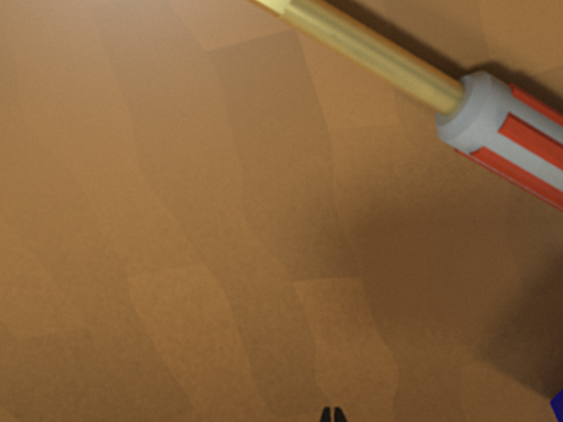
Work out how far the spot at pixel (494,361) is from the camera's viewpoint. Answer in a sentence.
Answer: The spot at pixel (494,361) has a depth from the camera of 22.3 centimeters.
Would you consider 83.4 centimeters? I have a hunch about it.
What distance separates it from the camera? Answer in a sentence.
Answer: The spot at pixel (494,361) is at a depth of 22.3 centimeters.
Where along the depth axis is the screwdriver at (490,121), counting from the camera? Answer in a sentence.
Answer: The z-distance from the camera to the screwdriver at (490,121) is 14.4 centimeters.
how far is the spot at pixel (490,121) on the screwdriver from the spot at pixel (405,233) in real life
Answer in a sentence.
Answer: The distance from the spot at pixel (490,121) on the screwdriver to the spot at pixel (405,233) is 5.7 centimeters.
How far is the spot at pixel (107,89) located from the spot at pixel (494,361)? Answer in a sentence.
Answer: As the crow flies, the spot at pixel (107,89) to the spot at pixel (494,361) is 17.3 centimeters.
